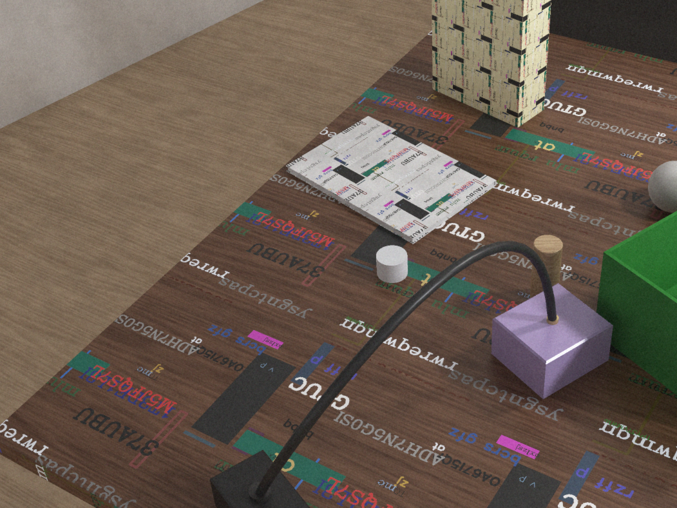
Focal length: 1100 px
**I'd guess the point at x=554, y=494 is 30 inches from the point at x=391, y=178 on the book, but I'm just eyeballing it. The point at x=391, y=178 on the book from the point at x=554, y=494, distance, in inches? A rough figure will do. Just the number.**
22

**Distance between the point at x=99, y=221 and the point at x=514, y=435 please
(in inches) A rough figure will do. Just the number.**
79

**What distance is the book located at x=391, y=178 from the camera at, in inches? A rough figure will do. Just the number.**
59

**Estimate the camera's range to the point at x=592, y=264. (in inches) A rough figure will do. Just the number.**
53

